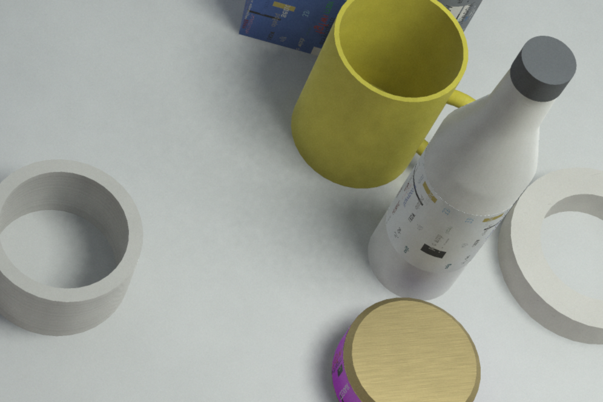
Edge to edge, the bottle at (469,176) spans 5.8 cm.
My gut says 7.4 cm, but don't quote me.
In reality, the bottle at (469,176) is 5.8 cm wide.
